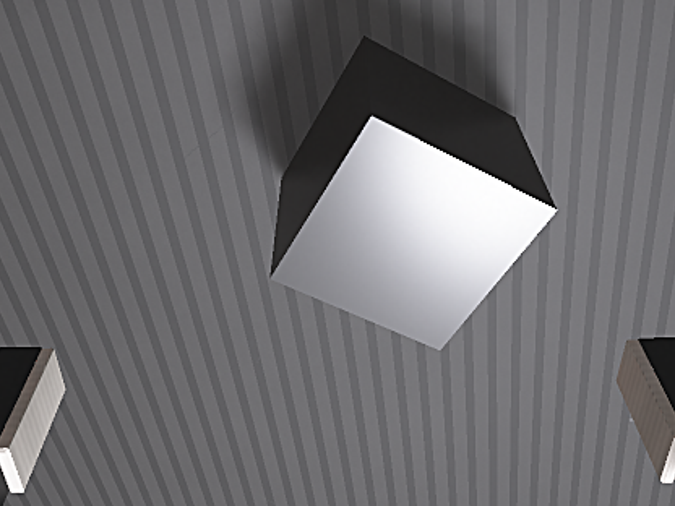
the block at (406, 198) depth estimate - 0.17 metres
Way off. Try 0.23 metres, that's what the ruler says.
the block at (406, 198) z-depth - 0.23 metres
